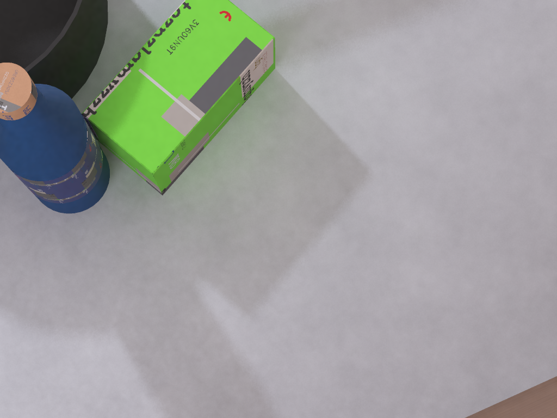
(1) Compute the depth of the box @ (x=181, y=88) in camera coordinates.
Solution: 889 mm.
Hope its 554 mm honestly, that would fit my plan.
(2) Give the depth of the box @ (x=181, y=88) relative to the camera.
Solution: 889 mm.
